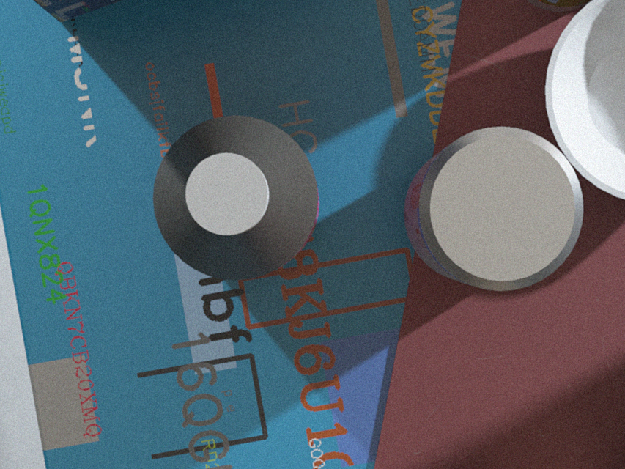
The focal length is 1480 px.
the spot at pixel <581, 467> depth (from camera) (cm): 71.3
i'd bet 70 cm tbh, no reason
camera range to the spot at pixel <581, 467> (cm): 71.3
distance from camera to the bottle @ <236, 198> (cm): 54.2
